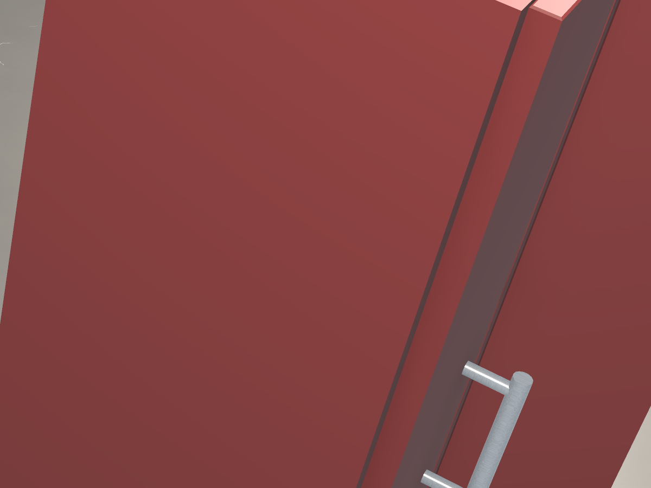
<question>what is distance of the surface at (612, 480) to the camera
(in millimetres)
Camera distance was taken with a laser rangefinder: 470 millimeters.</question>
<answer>470 millimeters</answer>
